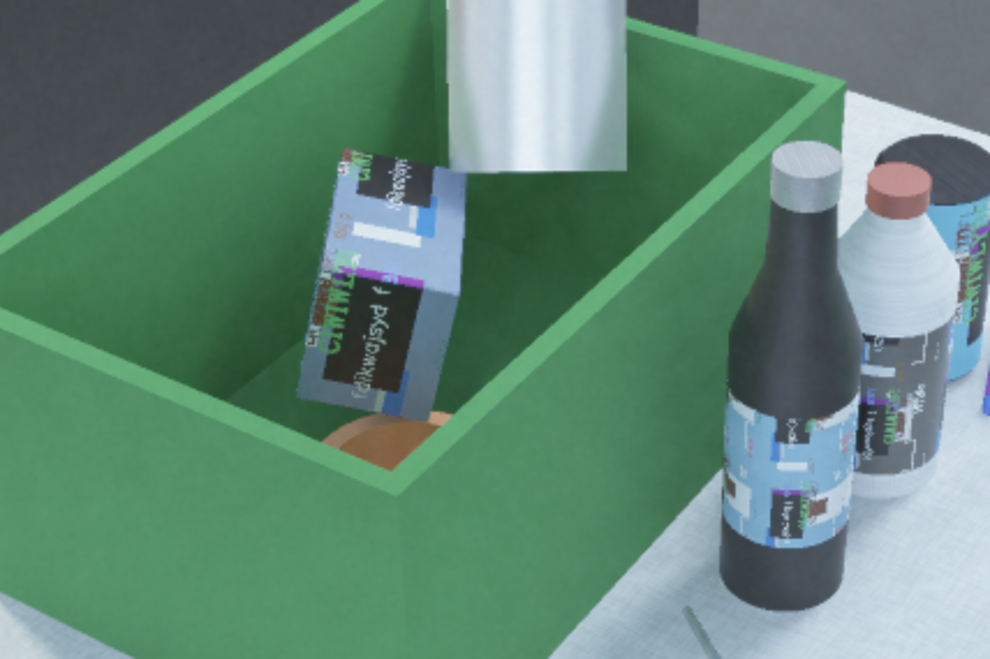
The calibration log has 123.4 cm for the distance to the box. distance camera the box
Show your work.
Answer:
Distance from the camera = 123.4 cm (your figure)
No estimate is needed, so the answer is 123.4 cm.
